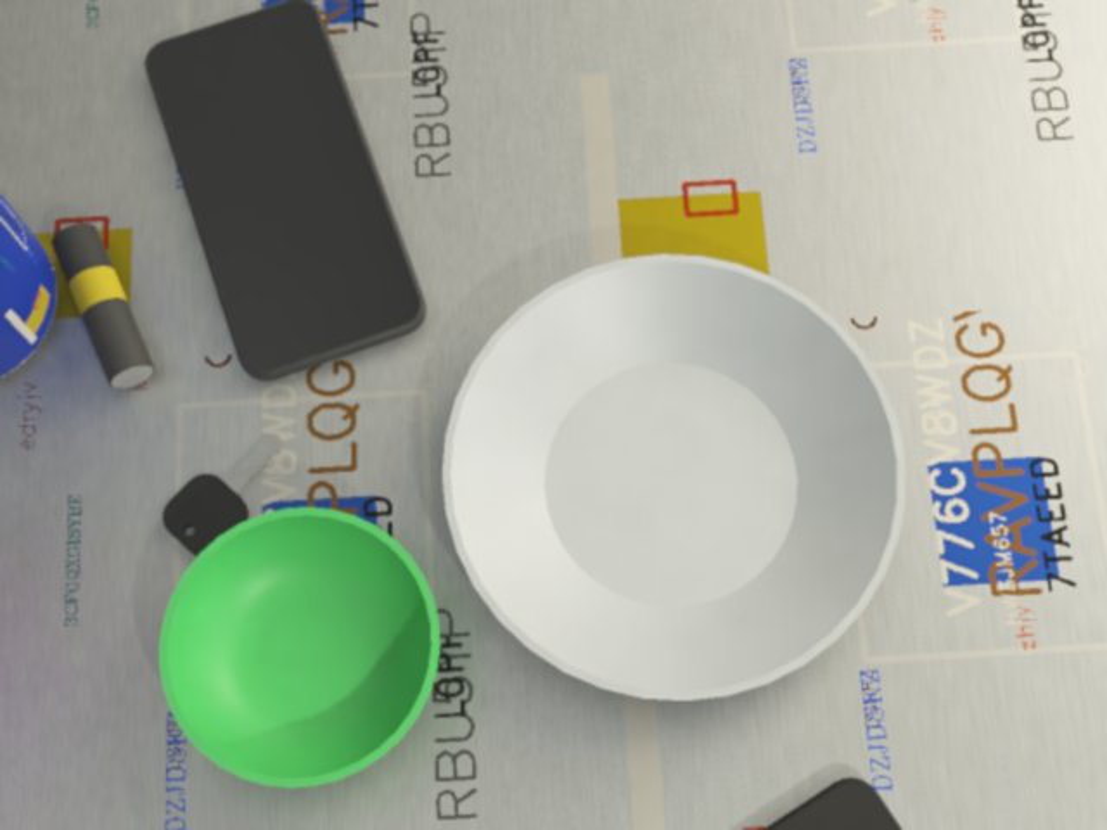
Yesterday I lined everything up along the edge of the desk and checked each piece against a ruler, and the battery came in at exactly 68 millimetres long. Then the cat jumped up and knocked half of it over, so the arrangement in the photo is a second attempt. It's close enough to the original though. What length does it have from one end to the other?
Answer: 68 millimetres.
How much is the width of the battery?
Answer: About 18 millimetres.
